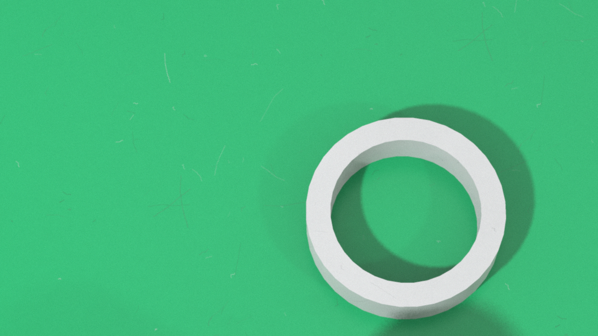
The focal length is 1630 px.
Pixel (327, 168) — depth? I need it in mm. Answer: 828 mm.
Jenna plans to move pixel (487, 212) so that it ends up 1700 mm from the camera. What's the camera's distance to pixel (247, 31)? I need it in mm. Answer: 881 mm.
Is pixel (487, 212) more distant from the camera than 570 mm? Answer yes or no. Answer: Yes.
